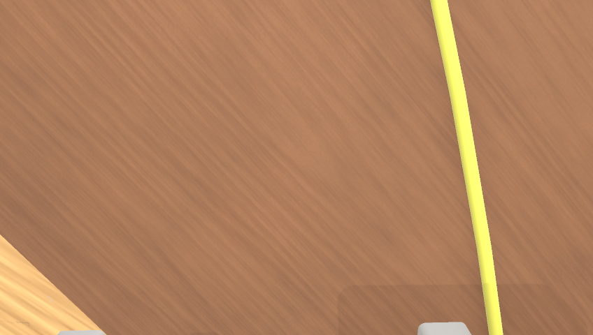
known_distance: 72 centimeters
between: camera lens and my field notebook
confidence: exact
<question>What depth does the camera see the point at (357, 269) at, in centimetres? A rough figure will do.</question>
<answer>Around 16 centimeters.</answer>
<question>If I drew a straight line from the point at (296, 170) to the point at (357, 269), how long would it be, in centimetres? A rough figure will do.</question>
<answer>It comes to 5 centimeters.</answer>
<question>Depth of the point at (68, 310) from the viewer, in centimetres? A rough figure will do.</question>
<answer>I'd estimate 17 centimeters.</answer>
